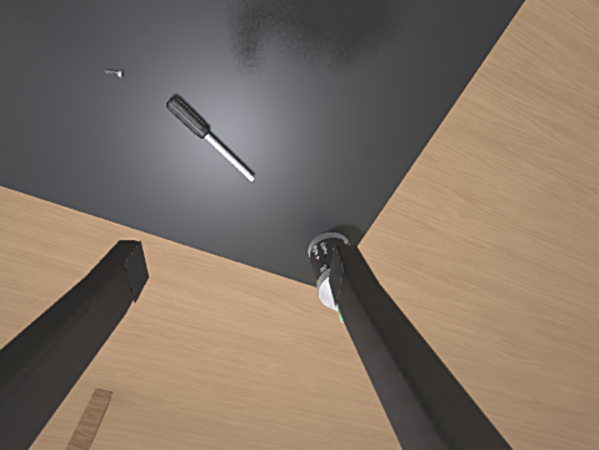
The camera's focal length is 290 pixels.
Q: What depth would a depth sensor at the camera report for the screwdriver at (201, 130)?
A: about 33.9 cm
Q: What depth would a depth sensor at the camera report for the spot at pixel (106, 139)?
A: about 34.3 cm
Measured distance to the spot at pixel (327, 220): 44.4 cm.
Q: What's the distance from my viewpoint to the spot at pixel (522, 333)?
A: about 196.7 cm
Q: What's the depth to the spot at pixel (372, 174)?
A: about 41.6 cm
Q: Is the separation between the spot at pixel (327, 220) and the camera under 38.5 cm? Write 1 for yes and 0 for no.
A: 0
